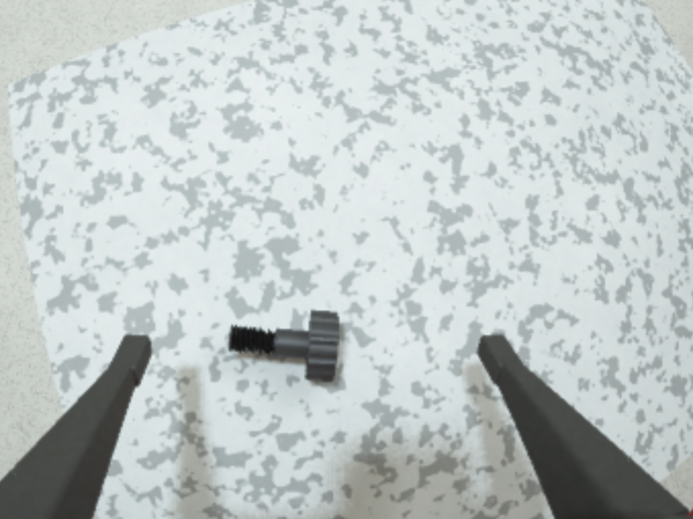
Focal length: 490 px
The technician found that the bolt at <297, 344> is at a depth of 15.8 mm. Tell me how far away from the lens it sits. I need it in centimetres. About 15.8 cm, going by the photo. Is 15.8 mm a typo?
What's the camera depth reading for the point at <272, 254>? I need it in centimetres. 18.1 cm.
